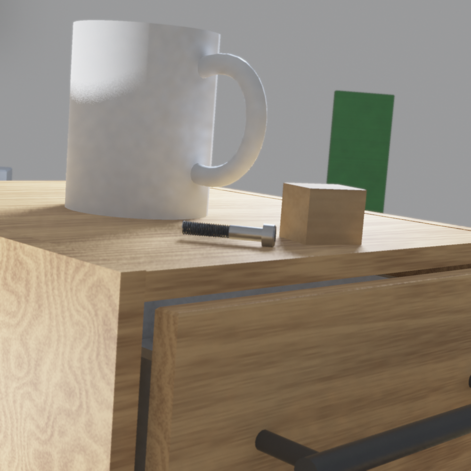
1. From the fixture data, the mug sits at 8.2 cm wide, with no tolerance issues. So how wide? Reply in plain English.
The stated value is 8.2 cm.
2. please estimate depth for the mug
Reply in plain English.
The depth is 34.6 cm.
